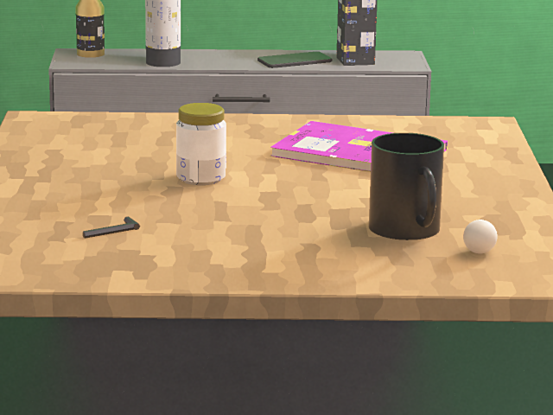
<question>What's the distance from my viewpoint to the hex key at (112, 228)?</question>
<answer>6.6 ft, roughly.</answer>
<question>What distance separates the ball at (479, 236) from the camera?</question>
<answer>The ball at (479, 236) sits about 6.4 ft away.</answer>
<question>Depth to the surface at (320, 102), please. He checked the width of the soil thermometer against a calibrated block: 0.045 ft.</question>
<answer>Around 12 ft.</answer>
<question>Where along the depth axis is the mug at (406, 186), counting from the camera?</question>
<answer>6.6 ft, roughly.</answer>
